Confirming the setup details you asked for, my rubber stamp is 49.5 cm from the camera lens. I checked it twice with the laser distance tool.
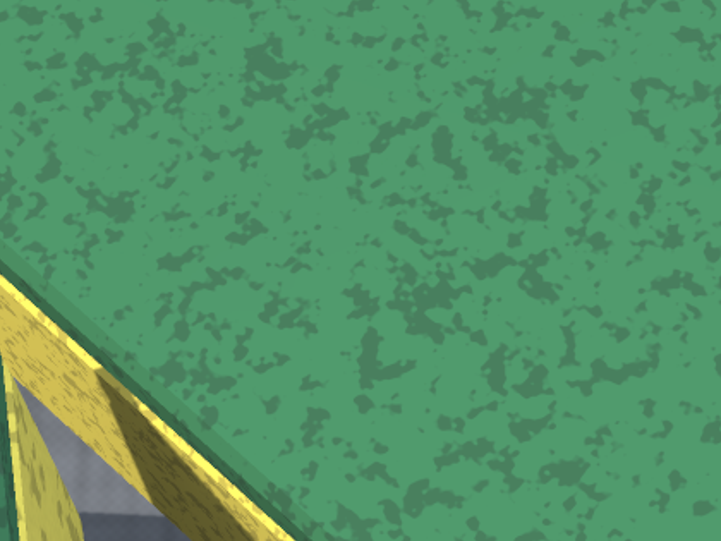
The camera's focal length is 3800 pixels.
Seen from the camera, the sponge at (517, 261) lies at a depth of 28.5 cm.
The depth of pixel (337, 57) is 29.7 cm.
